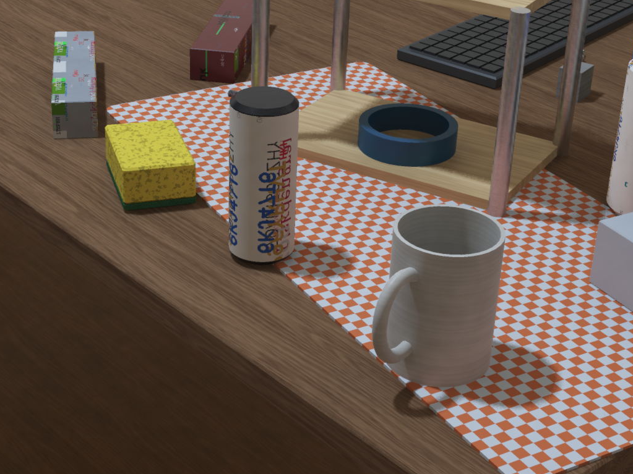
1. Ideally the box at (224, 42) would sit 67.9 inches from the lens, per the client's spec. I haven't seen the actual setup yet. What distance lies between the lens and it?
54 inches
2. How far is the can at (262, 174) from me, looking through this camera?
38.6 inches
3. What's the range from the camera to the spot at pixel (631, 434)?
33.2 inches
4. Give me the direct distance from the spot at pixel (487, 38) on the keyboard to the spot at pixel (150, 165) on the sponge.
21.3 inches
